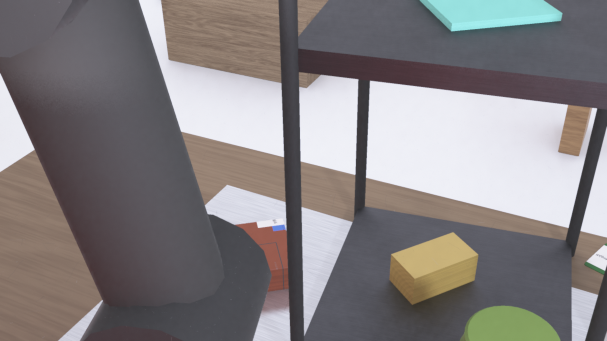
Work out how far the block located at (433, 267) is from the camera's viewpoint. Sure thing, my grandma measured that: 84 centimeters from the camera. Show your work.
Depth ~ 84.0 cm (as stated)
So the depth is 84.0 cm.
